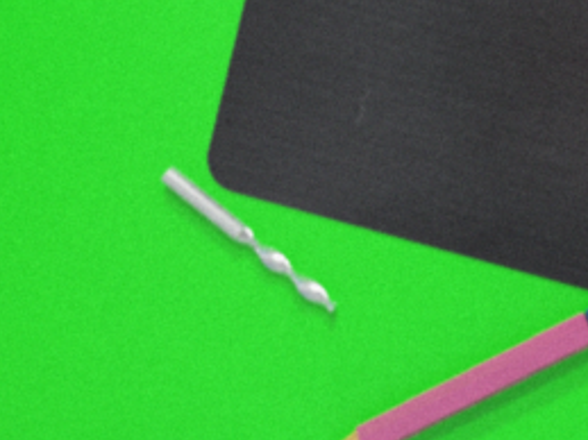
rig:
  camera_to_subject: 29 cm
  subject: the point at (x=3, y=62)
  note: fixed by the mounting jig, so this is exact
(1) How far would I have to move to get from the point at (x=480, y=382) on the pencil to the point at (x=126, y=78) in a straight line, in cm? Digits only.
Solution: 12.3
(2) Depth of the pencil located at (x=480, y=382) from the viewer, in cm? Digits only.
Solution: 27
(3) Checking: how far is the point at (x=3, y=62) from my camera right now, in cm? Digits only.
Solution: 29
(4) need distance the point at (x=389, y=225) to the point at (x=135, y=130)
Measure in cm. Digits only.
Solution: 7.3
